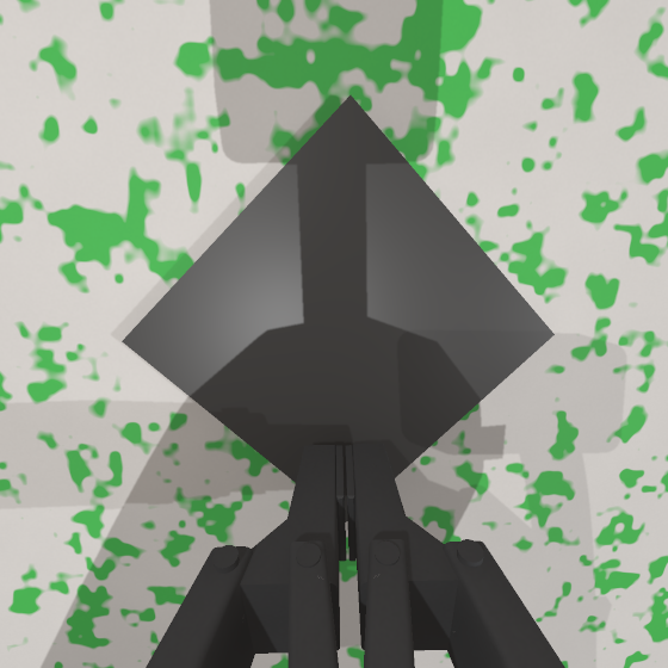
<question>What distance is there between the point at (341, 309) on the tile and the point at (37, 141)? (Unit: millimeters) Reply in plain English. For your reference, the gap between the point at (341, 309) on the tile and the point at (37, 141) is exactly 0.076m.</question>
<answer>It's 76 mm, as stated.</answer>
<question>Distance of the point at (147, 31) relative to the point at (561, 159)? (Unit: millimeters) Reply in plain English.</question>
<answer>Straight line: 97 mm.</answer>
